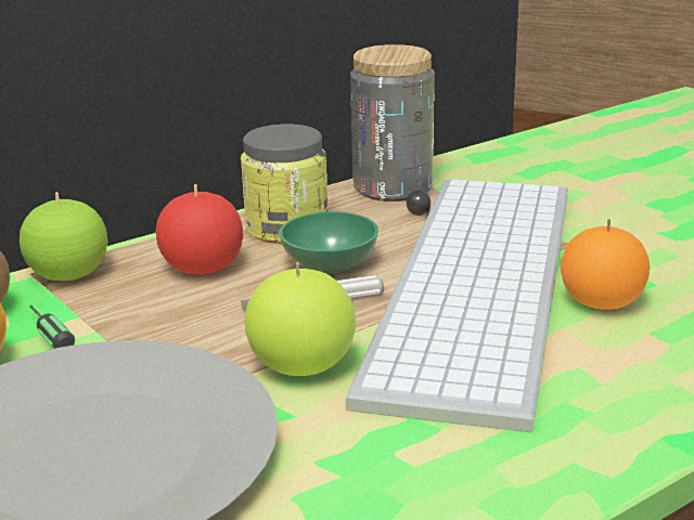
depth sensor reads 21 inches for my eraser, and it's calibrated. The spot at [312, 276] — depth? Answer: Depth: 29.5 inches.
